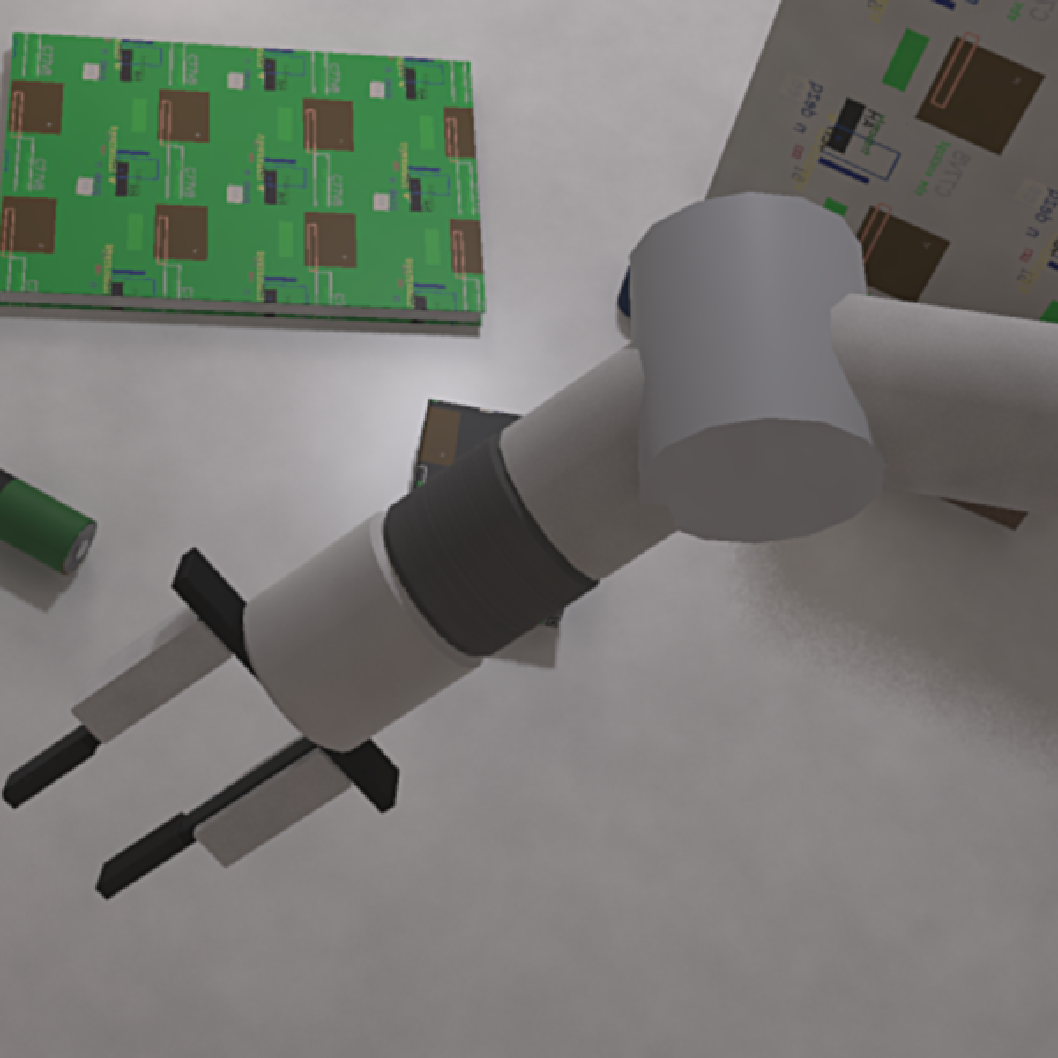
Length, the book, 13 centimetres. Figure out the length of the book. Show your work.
True size = 13.0 cm (from the question)
Answer: 13.0 cm
